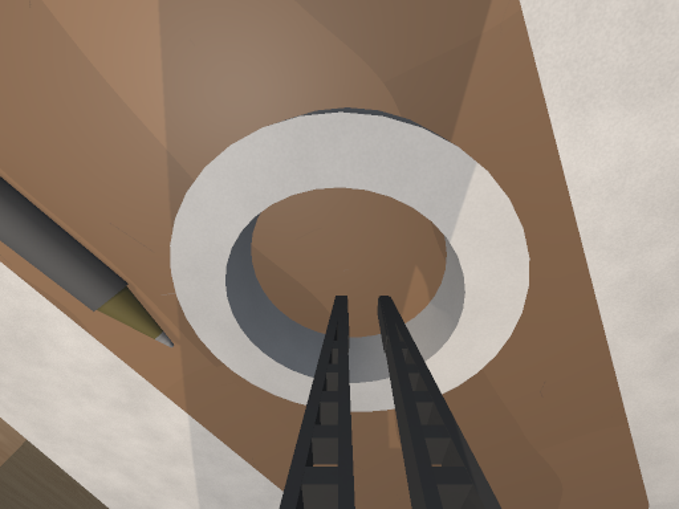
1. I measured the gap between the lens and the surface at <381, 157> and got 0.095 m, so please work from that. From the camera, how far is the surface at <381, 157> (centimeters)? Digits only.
9.5
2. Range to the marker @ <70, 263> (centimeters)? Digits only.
14.7
